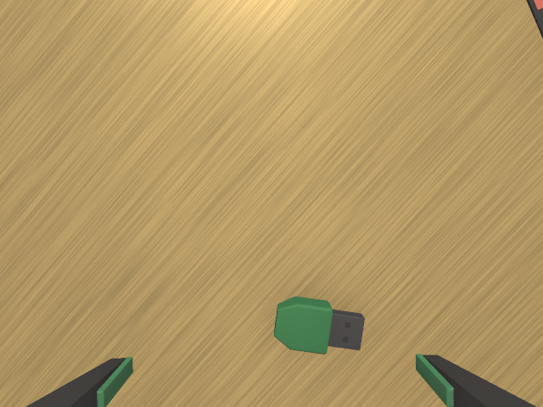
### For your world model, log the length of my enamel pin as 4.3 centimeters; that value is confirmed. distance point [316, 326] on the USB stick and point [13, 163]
12.6 centimeters

